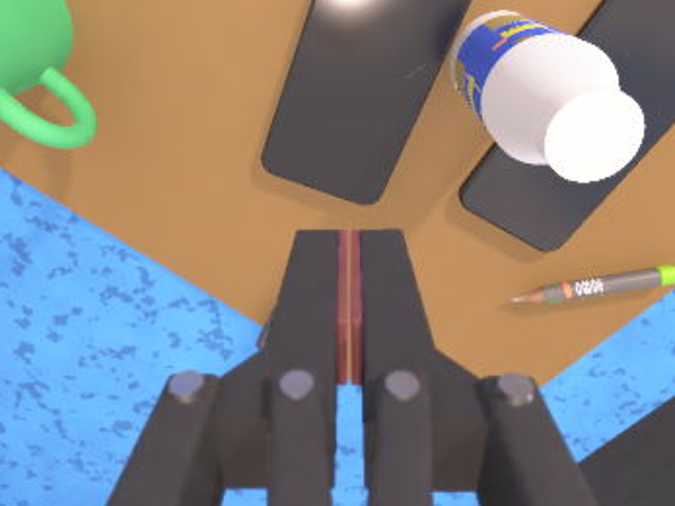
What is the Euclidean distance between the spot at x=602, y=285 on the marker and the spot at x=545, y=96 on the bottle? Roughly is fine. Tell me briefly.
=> 8 inches
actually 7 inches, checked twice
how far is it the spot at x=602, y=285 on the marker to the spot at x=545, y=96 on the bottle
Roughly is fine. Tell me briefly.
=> The answer is 7 inches.
